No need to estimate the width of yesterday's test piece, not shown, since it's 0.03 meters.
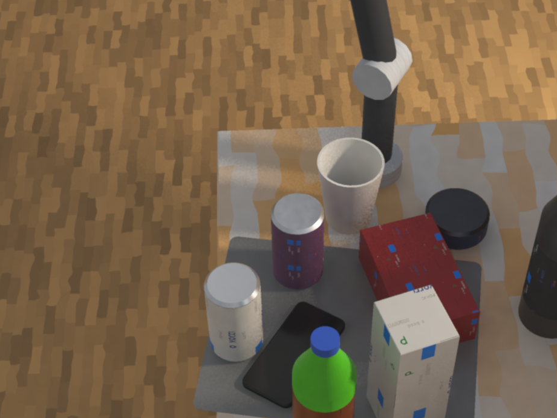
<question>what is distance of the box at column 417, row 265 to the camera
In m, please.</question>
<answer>about 1.44 meters</answer>
